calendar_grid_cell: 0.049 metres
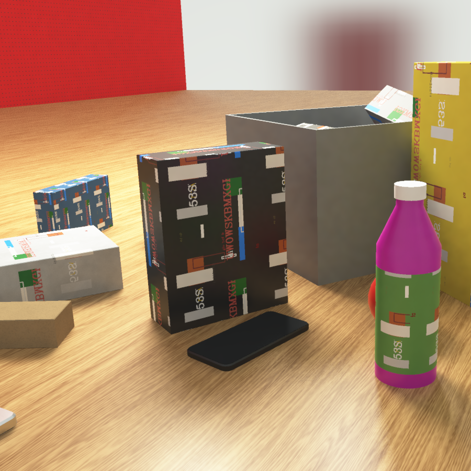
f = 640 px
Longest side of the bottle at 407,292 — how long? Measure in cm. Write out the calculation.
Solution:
Distance ~ 61.0 cm
Opposite edges: (405, 387), (410, 180)
Size in pixels = sqrt((410 - 405)**2 + (387 - 180)**2) = 207 px
Actual size = distance * size in pixels / focal length = 61.0 * 207 / 640 = 19.7 cm
